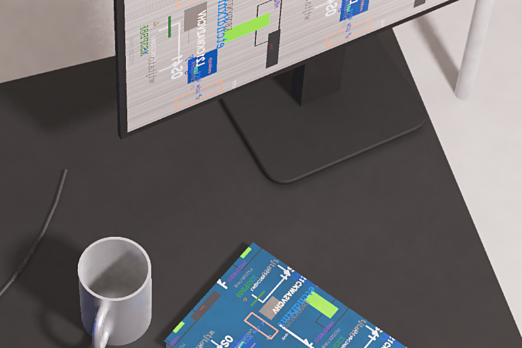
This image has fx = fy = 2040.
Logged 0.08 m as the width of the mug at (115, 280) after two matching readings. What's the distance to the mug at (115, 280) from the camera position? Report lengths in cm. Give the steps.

True size = 8.0 cm (from the question)
Endpoints: (79, 295), (151, 294)
Size in pixels = sqrt((151 - 79)**2 + (295 - 294)**2) = 72 px
Depth = focal length * true size / size in pixels = 2040 * 8.0 / 72 = 226.7 cm
